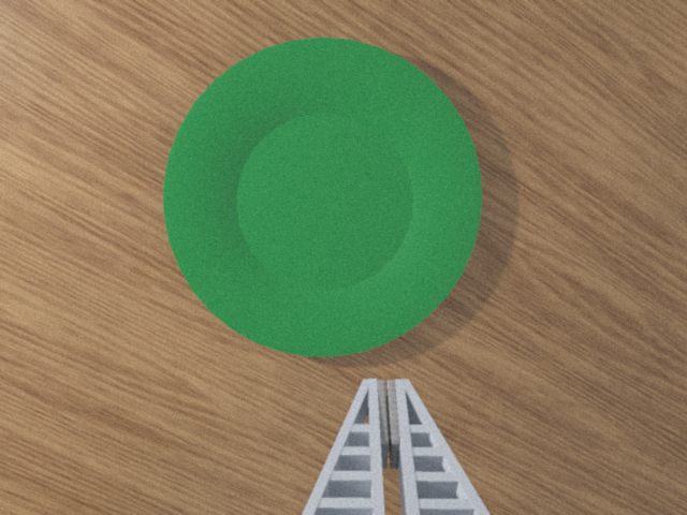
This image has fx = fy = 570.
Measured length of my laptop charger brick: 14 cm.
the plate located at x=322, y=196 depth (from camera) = 35.8 cm
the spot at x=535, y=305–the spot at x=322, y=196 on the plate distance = 16.8 cm
